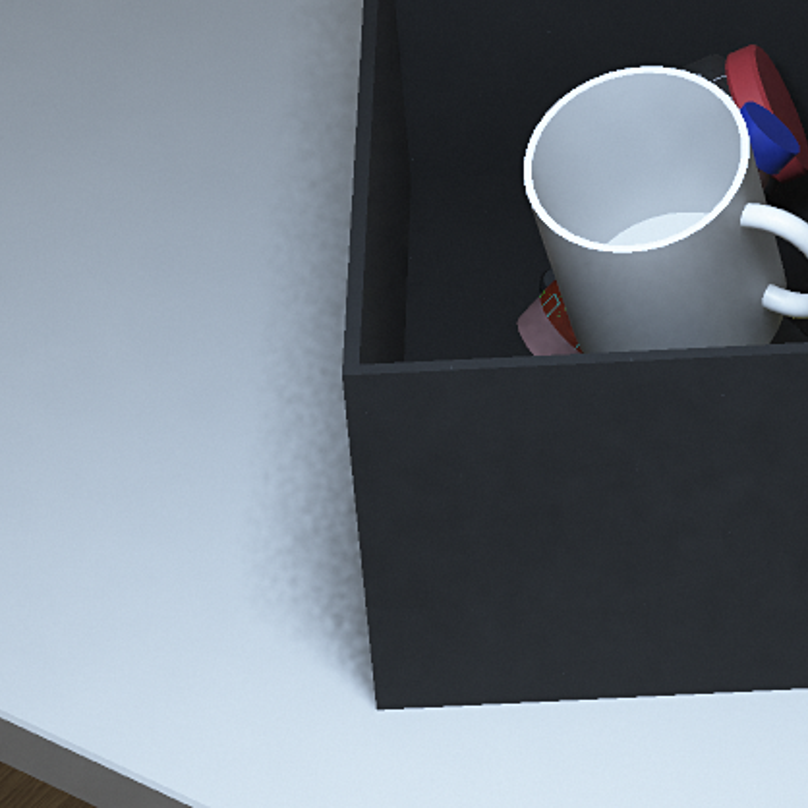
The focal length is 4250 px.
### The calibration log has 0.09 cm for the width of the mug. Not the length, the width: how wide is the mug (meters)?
That 0.09 cm doesn't fit this picture. I'd estimate 0.09 m.

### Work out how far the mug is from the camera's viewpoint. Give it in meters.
1.73 m

